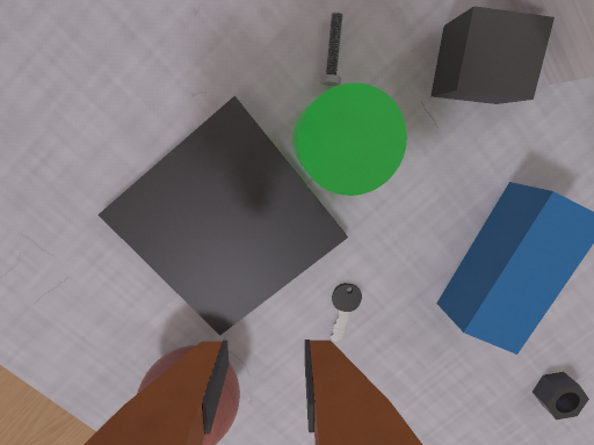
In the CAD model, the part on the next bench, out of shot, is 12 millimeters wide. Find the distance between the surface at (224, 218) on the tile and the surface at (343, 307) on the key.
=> About 92 millimeters.
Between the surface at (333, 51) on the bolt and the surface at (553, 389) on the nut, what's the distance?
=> They're about 256 millimeters apart.
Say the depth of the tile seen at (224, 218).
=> Maybe 192 millimeters.
